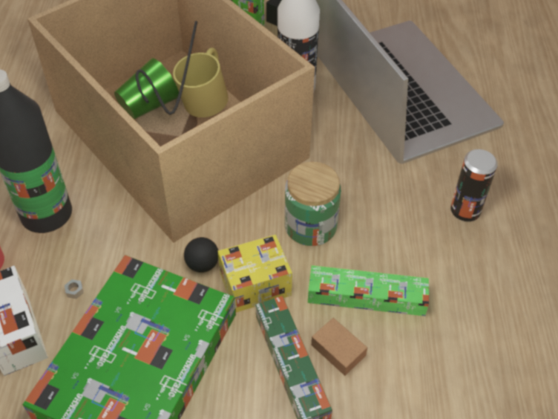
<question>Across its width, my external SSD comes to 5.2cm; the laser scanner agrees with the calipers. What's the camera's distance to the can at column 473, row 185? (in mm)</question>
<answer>1221 millimetres.</answer>
